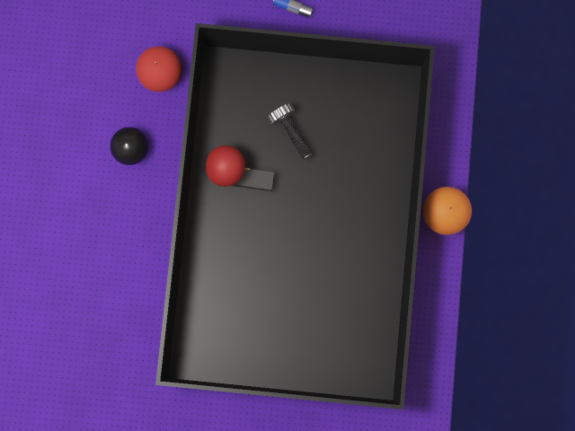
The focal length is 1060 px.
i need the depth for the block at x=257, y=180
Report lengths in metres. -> about 1.8m
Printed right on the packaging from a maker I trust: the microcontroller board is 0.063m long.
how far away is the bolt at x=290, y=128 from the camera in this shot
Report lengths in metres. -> about 1.8m
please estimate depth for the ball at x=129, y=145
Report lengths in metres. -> about 1.8m
